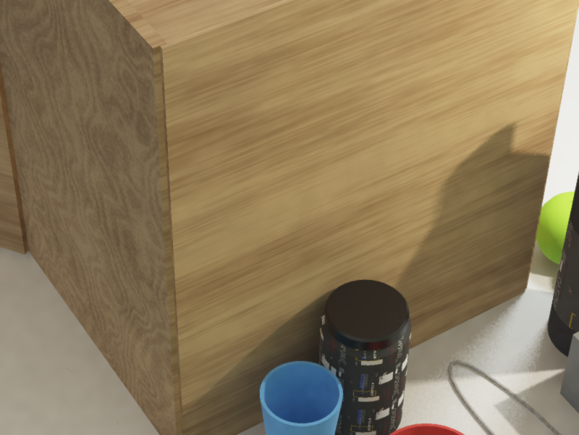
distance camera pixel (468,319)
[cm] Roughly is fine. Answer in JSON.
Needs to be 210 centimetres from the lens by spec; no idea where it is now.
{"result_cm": 150}

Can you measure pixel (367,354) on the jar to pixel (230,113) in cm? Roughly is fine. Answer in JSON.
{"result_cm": 28}

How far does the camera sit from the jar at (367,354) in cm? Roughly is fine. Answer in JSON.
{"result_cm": 129}

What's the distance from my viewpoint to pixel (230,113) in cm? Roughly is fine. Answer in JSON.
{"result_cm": 112}

